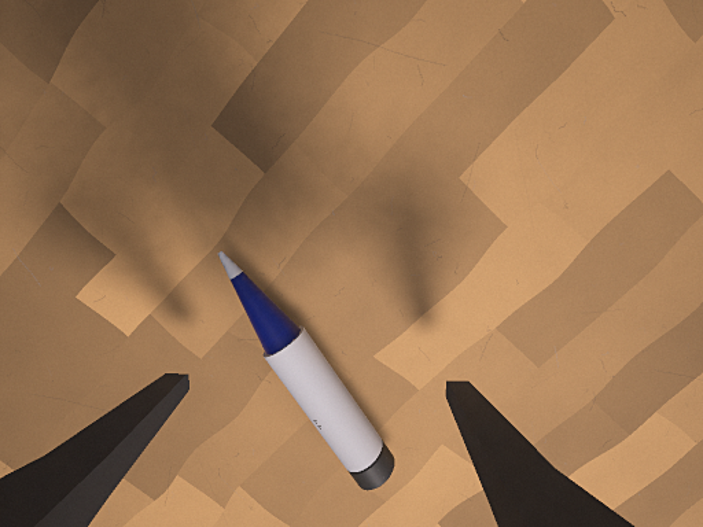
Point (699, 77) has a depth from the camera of 12.2 cm.
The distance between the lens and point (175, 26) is 11.9 cm.
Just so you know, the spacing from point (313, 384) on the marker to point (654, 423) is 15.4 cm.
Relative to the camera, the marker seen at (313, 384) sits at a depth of 14 cm.
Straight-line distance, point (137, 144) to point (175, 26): 4.4 cm.
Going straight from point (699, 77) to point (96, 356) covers 26 cm.
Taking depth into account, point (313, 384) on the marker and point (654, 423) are 15.4 cm apart.
